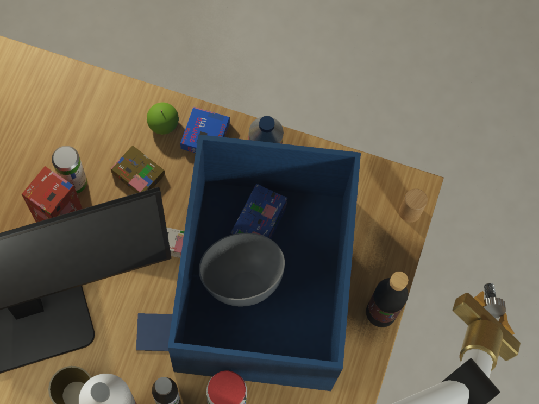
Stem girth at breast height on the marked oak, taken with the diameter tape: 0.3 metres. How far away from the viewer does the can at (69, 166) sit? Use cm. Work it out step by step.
Physical size ≈ 5.0 cm
Opposite edges: (58, 174), (82, 164)
Size in the image = √((82 - 58)² + (174 - 164)²) = 26 px
Focal length ≈ 1060 px
Depth = focal length × physical size / size in the image = 1060 × 5.0 / 26 = 203.8 cm
